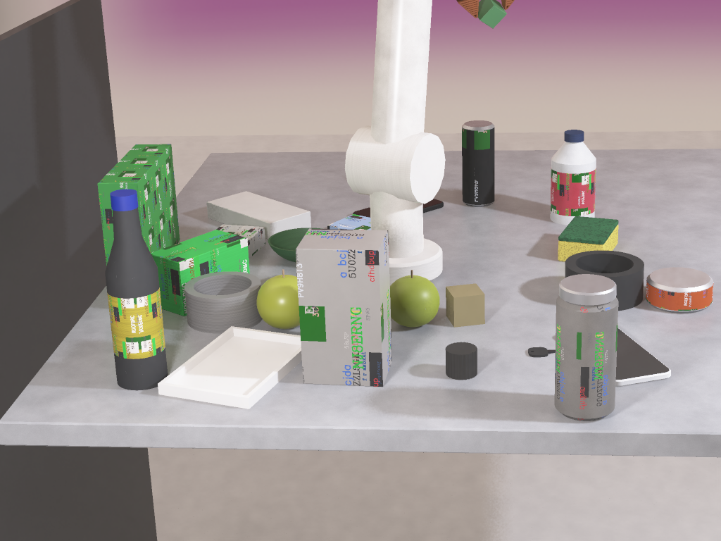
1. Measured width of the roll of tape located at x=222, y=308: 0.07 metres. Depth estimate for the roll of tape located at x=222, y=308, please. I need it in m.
1.26 m
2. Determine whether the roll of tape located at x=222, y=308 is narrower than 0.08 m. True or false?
true
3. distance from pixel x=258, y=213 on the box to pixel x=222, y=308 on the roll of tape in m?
0.32 m
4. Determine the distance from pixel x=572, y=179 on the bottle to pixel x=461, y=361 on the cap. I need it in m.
0.45 m
